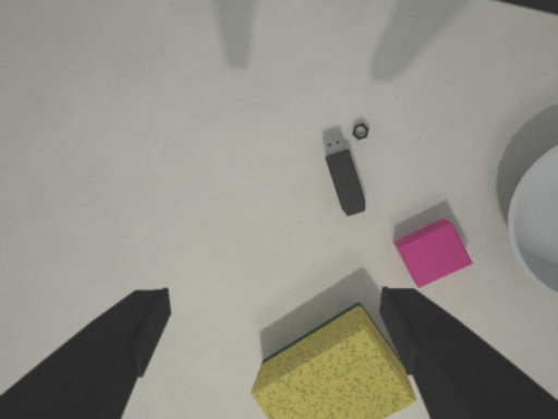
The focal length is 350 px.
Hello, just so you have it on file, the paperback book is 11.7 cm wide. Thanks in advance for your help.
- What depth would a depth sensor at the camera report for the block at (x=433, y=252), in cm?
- 21.7 cm
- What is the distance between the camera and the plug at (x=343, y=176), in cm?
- 22.9 cm
